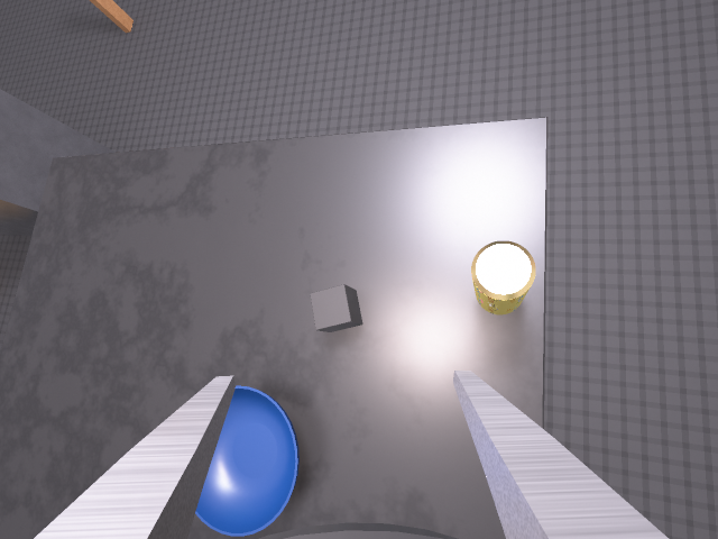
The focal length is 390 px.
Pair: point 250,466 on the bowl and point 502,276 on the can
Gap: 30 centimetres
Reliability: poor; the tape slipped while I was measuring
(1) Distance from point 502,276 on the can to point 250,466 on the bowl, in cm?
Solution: 40.2 centimetres
